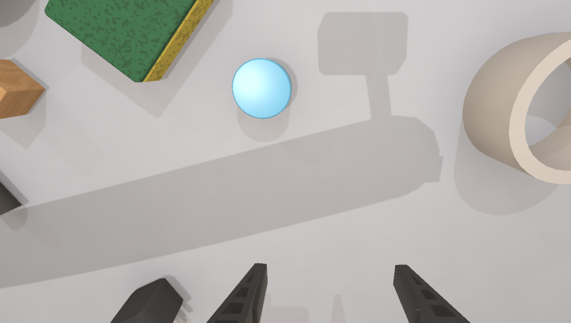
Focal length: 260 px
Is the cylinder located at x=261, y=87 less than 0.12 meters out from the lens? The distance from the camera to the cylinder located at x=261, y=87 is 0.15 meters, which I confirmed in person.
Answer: no
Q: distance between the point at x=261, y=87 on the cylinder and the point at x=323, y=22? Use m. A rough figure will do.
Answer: 0.06 meters
